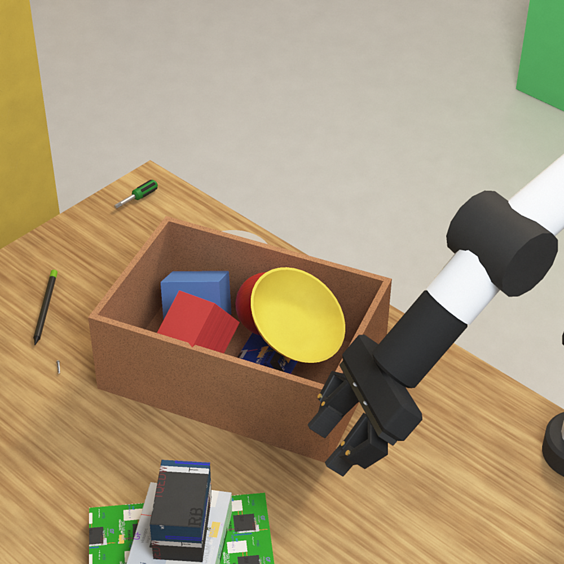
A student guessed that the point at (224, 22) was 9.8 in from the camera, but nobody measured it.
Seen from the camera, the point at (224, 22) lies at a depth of 134.4 in.
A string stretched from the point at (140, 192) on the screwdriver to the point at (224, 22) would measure 67.9 in.
